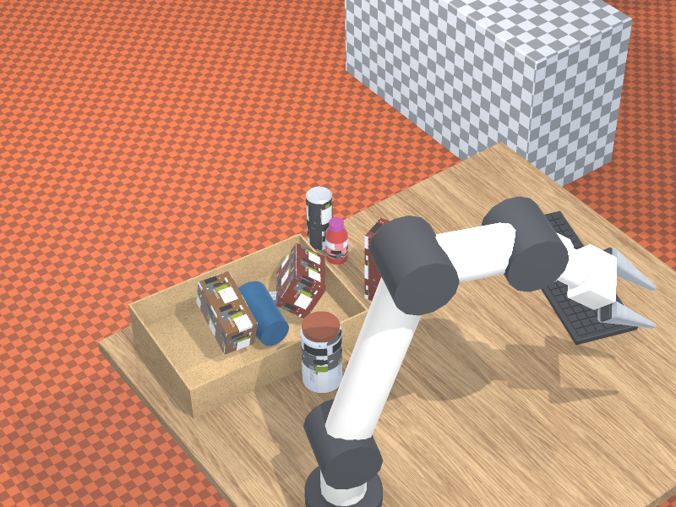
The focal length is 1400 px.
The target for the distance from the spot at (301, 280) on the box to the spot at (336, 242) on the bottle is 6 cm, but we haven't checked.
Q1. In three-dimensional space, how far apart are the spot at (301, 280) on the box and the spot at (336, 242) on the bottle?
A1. Approximately 20 cm.

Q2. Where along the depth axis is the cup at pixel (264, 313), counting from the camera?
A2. Approximately 265 cm.

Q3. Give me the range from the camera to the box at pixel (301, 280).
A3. Approximately 265 cm.

